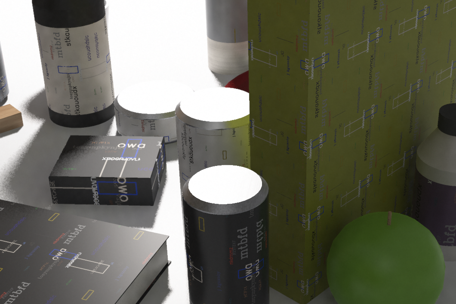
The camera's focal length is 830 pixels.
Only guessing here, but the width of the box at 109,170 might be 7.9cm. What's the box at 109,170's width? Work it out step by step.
Depth ≈ 74.4 cm
Edges: (53, 169), (163, 171)
Size in the image = √((163 - 53)² + (171 - 169)²) = 110 px
Actual size = depth × size in the image / focal length = 74.4 × 110 / 830 = 9.9 cm
